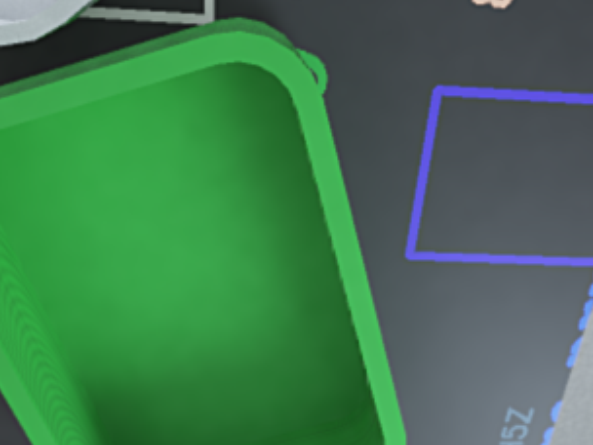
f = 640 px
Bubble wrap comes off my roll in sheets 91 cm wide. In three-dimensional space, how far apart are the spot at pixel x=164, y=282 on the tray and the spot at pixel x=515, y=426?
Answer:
roughly 16.8 cm
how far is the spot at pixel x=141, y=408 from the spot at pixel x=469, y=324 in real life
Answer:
roughly 13.9 cm
